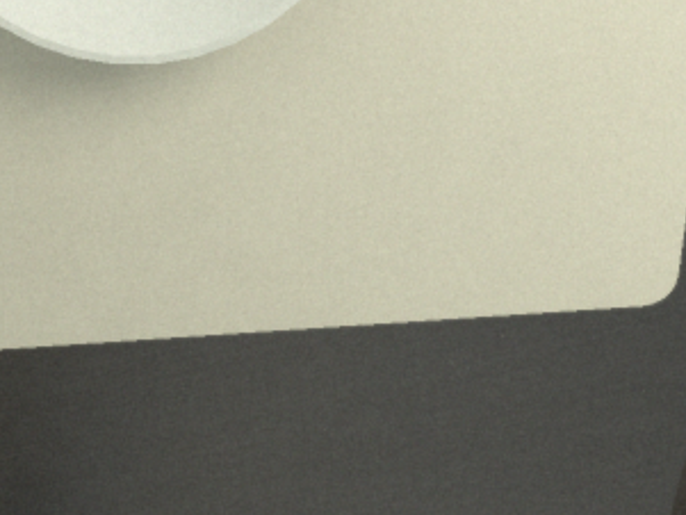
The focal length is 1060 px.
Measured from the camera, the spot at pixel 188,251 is 16.3 in away.
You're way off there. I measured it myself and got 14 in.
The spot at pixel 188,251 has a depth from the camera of 14 in.
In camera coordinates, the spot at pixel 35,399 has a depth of 15.2 in.
